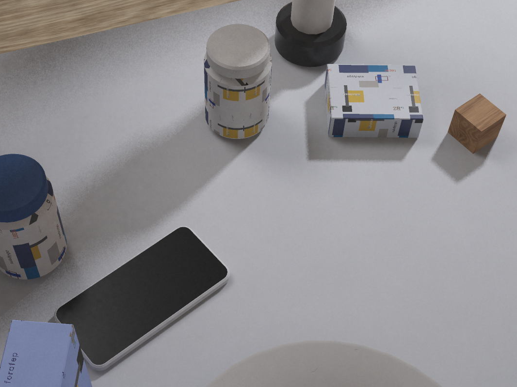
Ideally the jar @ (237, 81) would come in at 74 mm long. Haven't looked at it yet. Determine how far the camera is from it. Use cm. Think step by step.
True span ≈ 10.9 cm
Edges: (237, 23), (237, 138)
Apparent span = 138 - 23 = 115 px
Focal length ≈ 880 px
Distance from the camera = focal length * true span / apparent span = 880 * 10.9 / 115 = 83.4 cm
